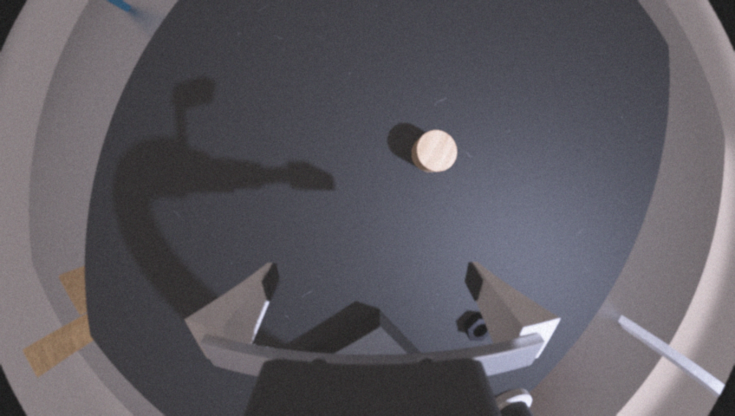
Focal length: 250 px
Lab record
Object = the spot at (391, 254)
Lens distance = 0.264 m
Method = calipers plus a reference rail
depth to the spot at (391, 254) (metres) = 0.264
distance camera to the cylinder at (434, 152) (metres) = 0.216
